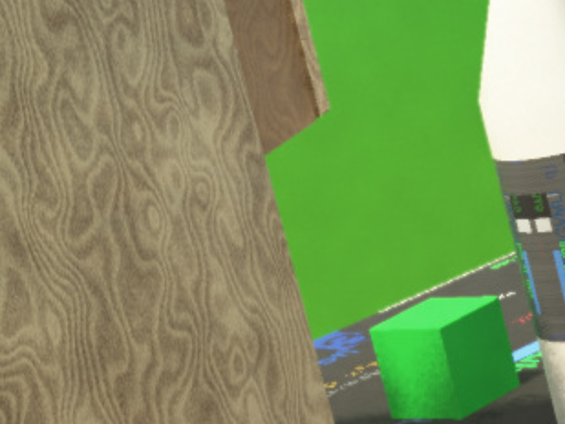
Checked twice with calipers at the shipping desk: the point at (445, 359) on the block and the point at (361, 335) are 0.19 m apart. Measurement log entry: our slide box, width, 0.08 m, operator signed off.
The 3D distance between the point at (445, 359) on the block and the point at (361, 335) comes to 0.19 m.
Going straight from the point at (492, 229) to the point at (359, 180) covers 0.25 m.
